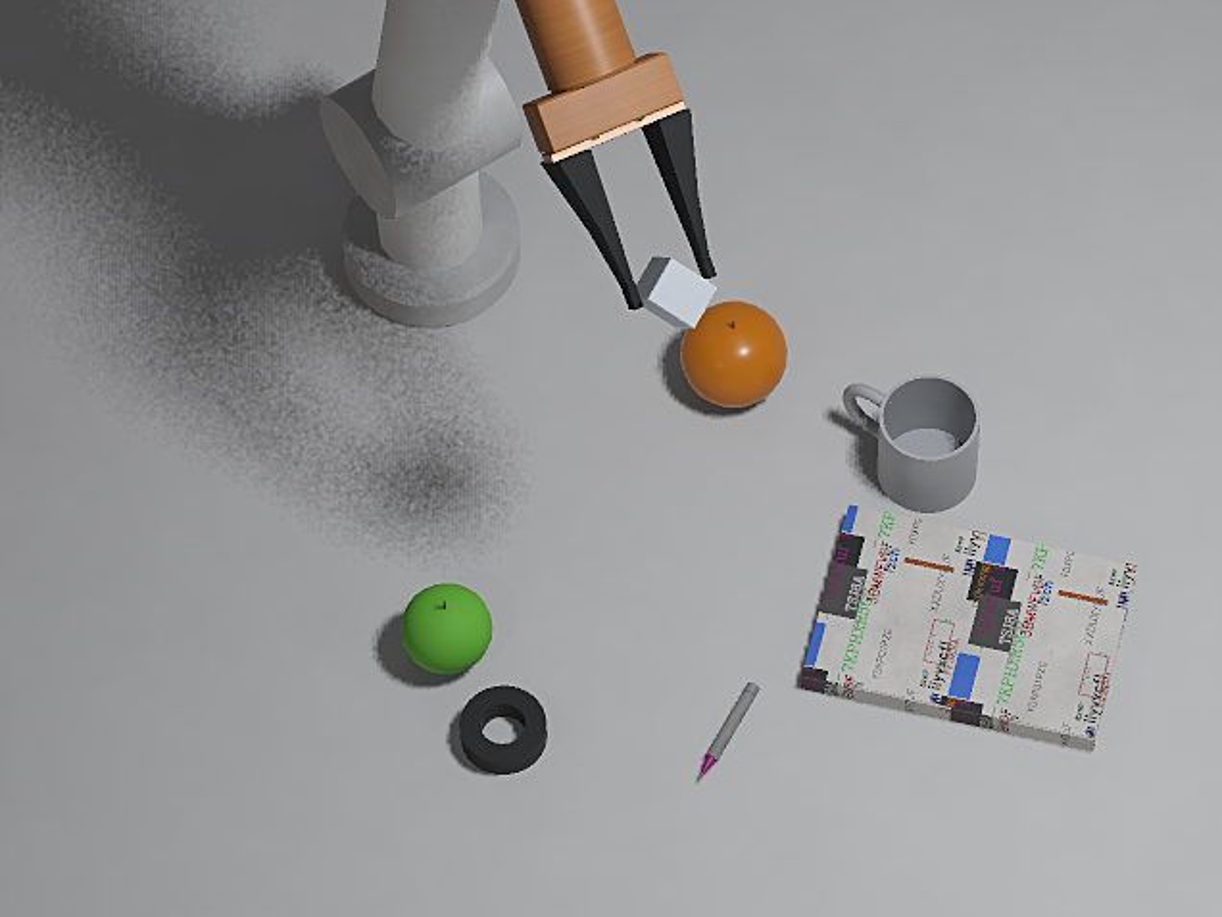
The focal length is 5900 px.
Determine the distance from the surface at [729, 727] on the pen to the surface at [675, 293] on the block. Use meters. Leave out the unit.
0.4
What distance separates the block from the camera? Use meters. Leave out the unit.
4
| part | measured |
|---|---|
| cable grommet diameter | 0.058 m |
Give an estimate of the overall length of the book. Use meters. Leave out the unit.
0.2
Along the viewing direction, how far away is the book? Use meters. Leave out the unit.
4.2
